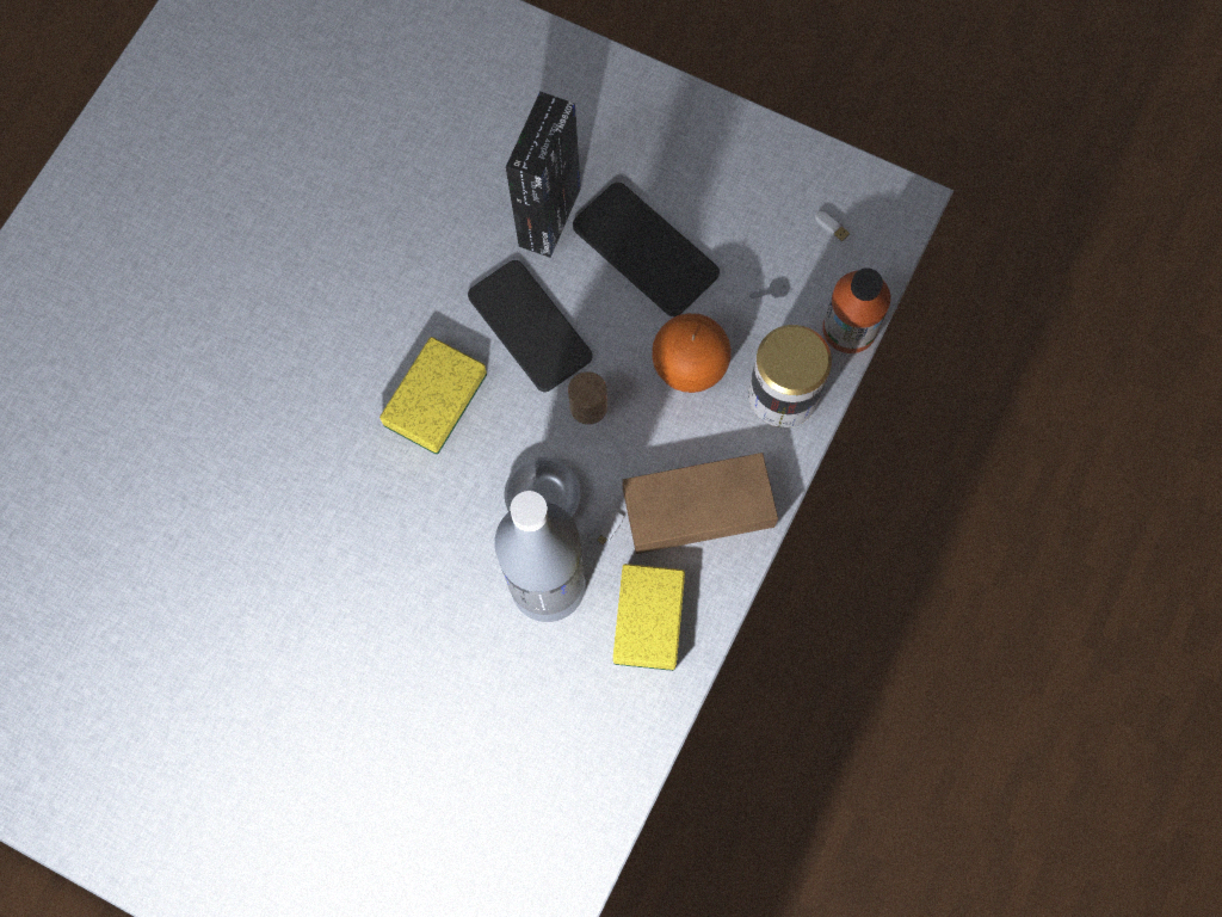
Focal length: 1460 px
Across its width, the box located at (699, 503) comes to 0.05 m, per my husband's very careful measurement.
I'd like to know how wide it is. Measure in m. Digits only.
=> 0.05
